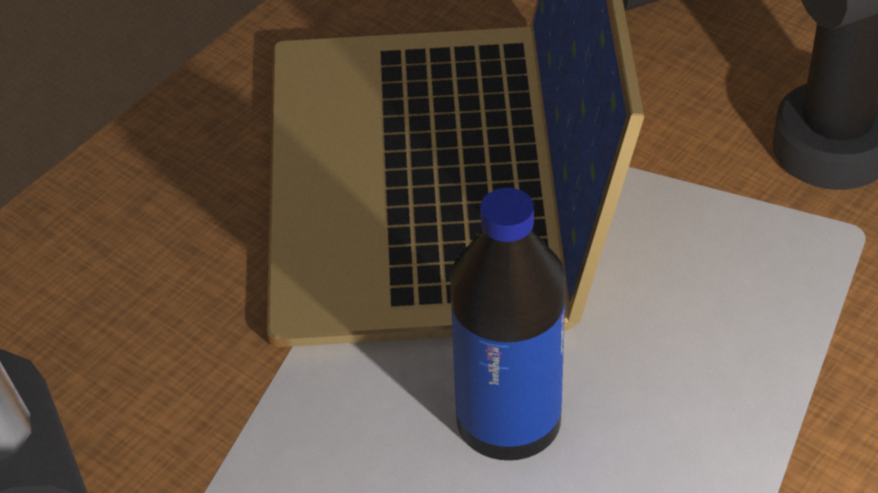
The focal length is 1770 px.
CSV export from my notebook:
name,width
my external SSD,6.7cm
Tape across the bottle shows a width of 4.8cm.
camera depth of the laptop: 93cm
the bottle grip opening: 4.8cm
